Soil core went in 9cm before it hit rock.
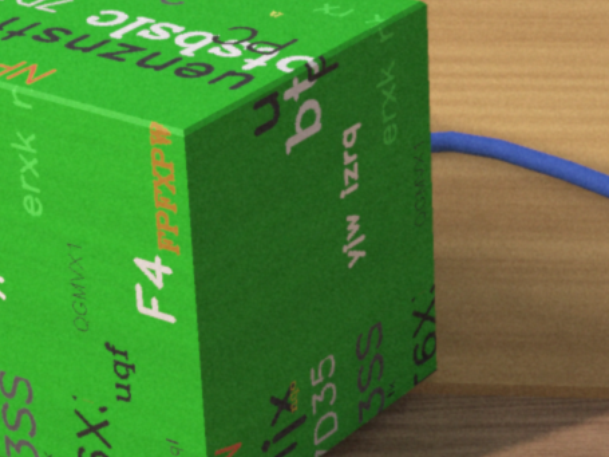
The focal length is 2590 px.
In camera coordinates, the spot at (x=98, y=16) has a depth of 47.2cm.
